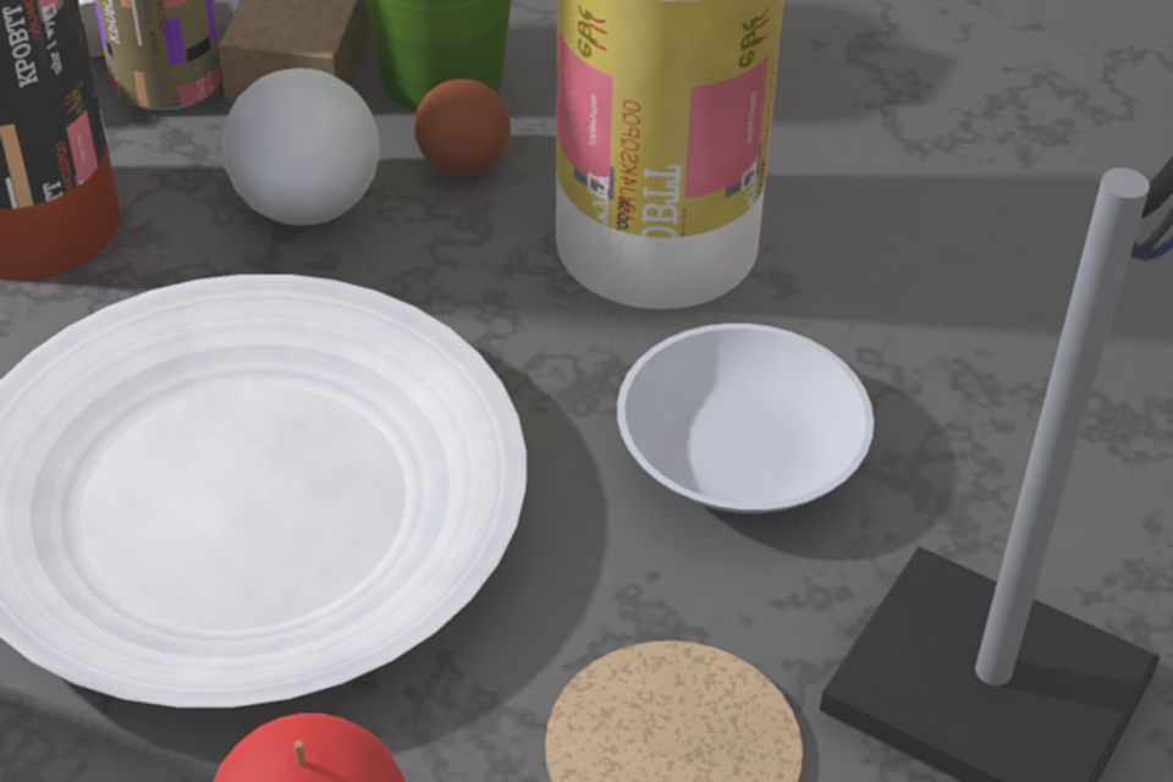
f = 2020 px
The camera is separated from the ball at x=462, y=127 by 87.6 cm.
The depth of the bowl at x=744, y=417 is 80.1 cm.
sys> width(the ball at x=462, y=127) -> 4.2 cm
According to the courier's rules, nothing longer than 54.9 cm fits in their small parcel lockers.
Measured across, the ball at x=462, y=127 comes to 4.2 cm.
